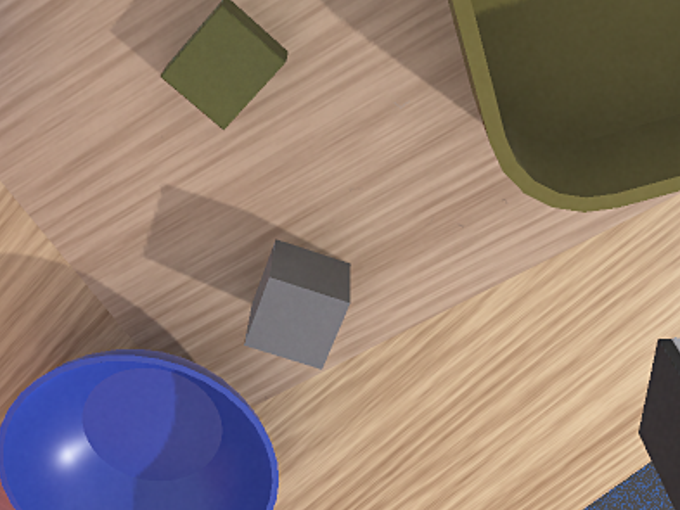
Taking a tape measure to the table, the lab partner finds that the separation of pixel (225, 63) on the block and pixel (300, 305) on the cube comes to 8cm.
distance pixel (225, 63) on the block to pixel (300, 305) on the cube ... 8cm
